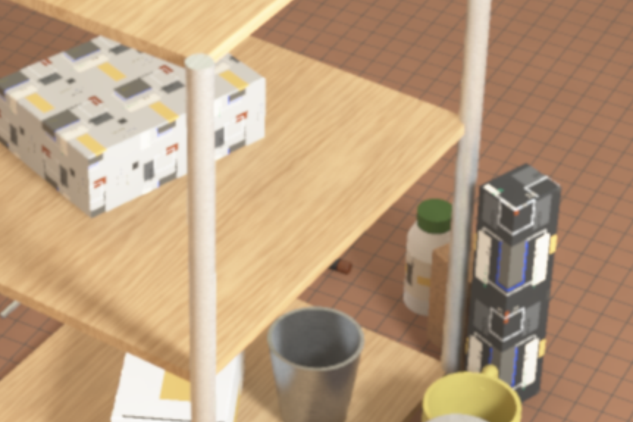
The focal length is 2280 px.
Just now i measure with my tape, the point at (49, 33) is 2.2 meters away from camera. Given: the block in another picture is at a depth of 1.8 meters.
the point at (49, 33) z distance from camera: 2.2 meters
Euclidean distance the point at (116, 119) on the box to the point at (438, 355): 0.4 meters
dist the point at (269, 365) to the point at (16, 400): 0.2 meters
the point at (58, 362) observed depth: 1.8 meters
